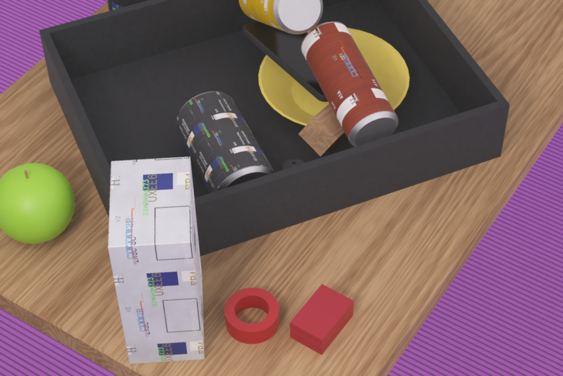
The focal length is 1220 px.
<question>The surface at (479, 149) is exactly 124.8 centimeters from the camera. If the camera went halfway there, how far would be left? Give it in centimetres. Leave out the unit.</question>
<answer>62.4</answer>
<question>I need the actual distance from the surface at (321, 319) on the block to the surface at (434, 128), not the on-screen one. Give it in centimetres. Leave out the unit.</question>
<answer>22.8</answer>
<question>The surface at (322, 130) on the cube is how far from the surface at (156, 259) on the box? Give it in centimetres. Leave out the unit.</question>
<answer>29.3</answer>
